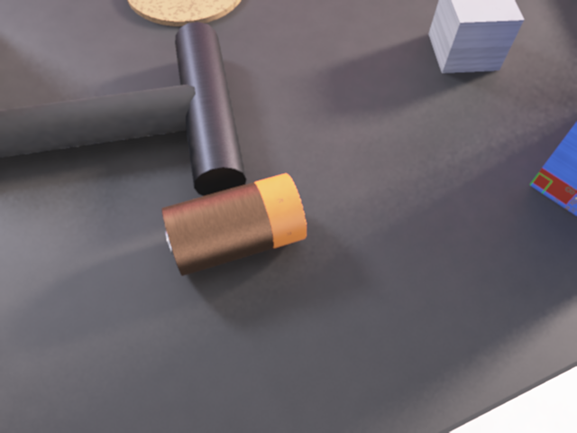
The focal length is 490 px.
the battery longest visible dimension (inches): 2.4
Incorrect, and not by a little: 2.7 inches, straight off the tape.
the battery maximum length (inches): 2.7
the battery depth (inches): 9.6
